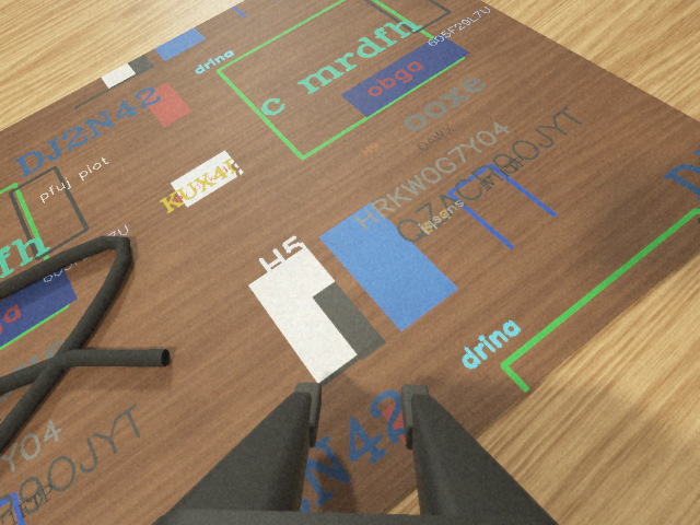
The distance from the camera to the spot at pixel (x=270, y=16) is 27.7 cm.
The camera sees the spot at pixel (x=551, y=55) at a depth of 22.9 cm.
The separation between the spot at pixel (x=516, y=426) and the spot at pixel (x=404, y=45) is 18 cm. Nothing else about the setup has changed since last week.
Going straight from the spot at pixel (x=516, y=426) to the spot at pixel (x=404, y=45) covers 18 cm.
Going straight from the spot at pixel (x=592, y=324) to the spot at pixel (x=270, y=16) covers 22.2 cm.
